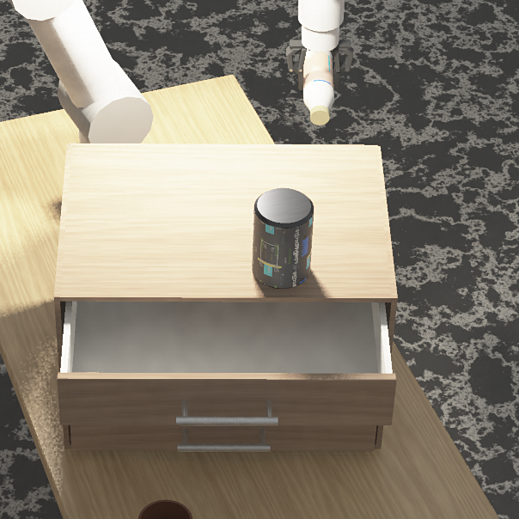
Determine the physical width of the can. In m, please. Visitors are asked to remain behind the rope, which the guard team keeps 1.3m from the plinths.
approx. 0.07m
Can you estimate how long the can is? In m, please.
approx. 0.13m
